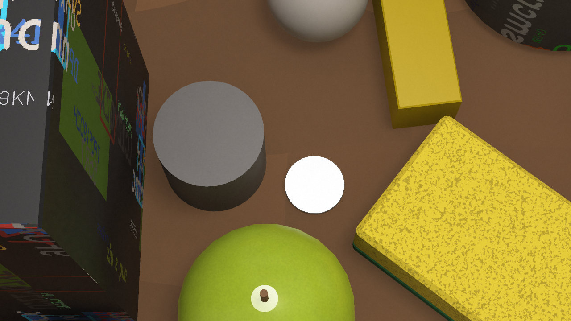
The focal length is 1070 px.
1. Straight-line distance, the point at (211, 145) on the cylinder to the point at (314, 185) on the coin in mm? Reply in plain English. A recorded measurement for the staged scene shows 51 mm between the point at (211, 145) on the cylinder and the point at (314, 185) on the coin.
I get 51 mm.
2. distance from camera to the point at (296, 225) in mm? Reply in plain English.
The camera is 407 mm from the point at (296, 225).
